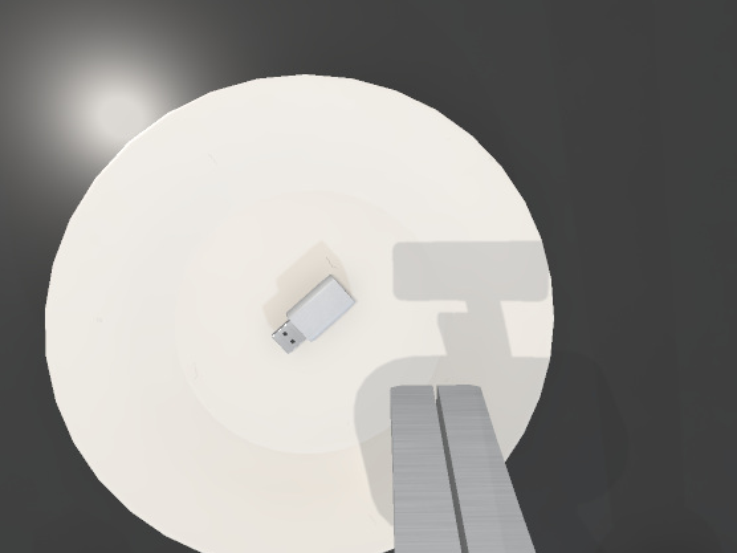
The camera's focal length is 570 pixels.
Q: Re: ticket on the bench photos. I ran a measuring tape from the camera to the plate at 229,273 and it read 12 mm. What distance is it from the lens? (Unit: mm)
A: About 274 mm, going by the photo. Is 12 mm a typo?
